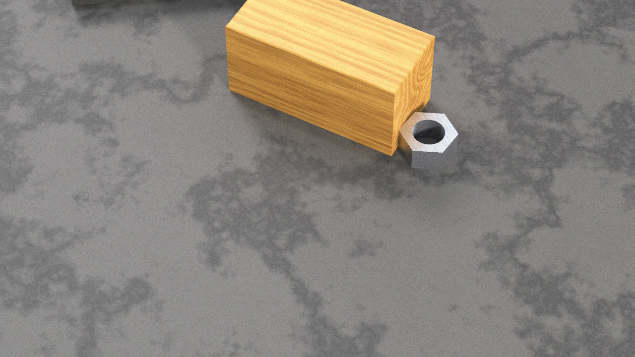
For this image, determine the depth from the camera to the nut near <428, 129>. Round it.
30 inches
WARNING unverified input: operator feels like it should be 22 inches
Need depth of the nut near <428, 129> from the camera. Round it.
30 inches
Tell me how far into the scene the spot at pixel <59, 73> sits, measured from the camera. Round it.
32 inches
